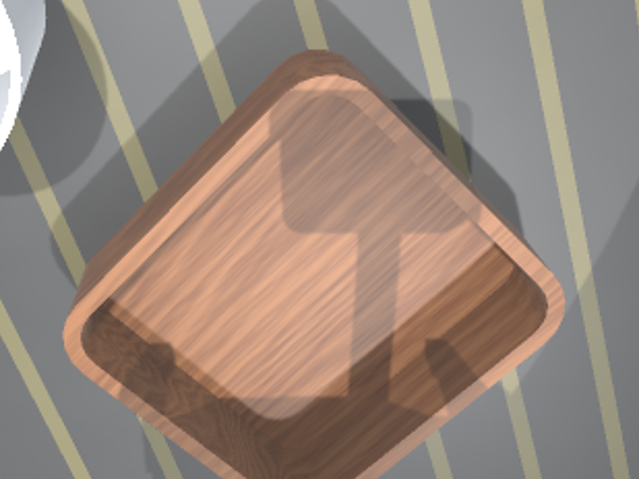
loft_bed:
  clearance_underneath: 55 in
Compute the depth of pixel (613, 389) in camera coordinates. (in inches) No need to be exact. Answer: That's 17 in.
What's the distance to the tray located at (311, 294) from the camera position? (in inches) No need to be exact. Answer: Looks like 15 in.
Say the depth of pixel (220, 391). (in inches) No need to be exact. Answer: Pixel (220, 391) sits about 16 in away.
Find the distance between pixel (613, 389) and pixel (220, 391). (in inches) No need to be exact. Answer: Close to 8 in.
